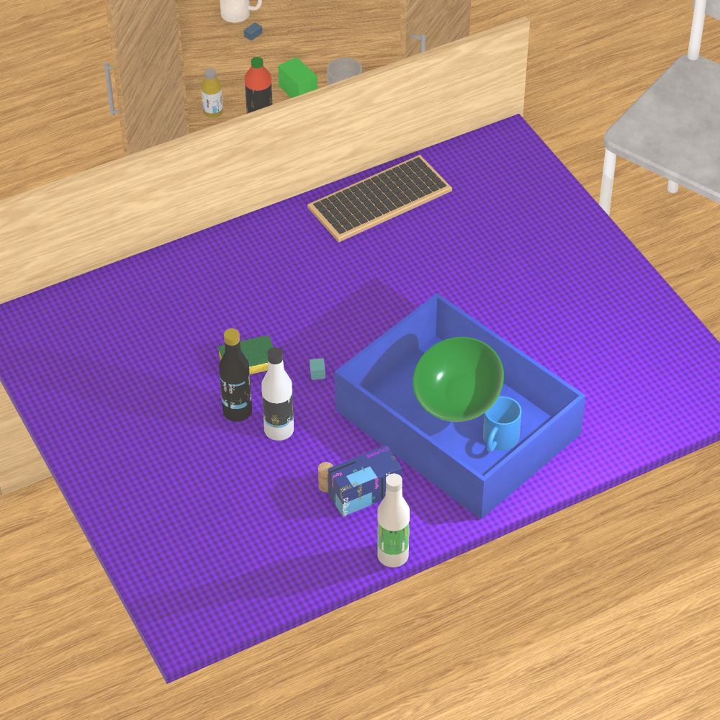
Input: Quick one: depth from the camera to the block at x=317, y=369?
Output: approx. 4.19m
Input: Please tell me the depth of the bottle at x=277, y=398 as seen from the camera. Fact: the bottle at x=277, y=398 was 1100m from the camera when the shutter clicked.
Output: About 4m, going by the photo. Is 1100m a typo?
